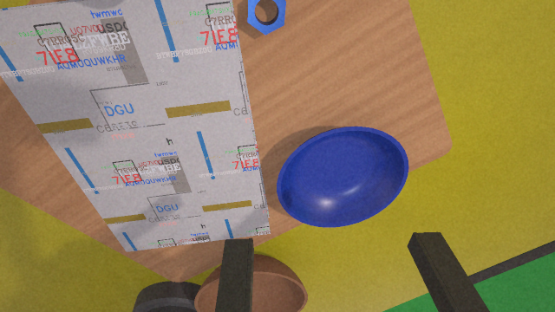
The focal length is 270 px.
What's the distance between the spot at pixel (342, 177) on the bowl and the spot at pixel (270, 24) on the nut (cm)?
12.8
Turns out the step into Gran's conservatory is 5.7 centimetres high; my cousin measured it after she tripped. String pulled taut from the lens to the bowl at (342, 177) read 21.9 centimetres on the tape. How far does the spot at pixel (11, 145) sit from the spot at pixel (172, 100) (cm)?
12.6
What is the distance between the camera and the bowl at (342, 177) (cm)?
21.9
